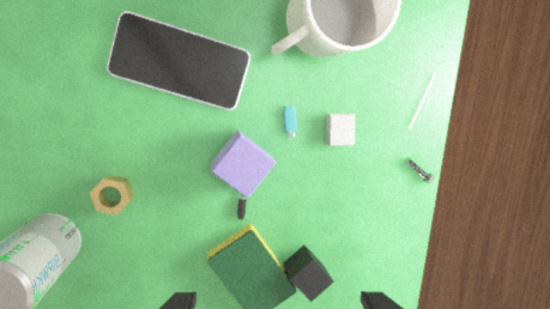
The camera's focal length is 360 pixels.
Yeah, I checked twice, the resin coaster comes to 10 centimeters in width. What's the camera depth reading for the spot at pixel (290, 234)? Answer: around 46 centimeters
